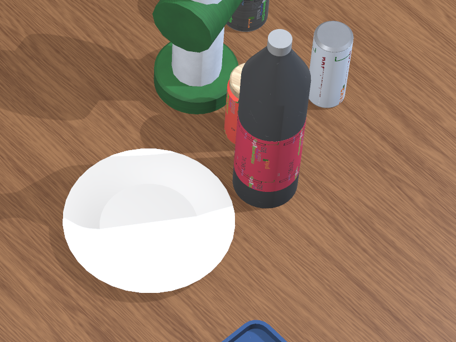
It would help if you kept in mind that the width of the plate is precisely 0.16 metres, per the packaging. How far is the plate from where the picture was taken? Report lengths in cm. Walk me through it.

Actual size = 16.0 cm (as stated)
Edges: (63, 220), (234, 220)
Size in pixels = 234 - 63 = 171 px
Focal length ≈ 2080 px
Depth = focal length * actual size / size in pixels = 2080 * 16.0 / 171 = 194.6 cm
